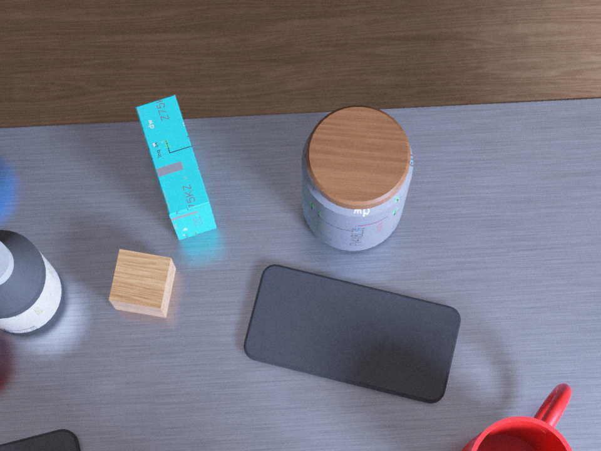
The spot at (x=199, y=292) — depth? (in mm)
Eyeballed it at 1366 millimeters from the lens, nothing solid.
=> approximately 991 millimeters
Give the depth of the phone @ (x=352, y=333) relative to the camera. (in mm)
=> approximately 975 millimeters
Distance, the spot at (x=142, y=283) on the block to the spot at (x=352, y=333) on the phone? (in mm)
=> approximately 153 millimeters
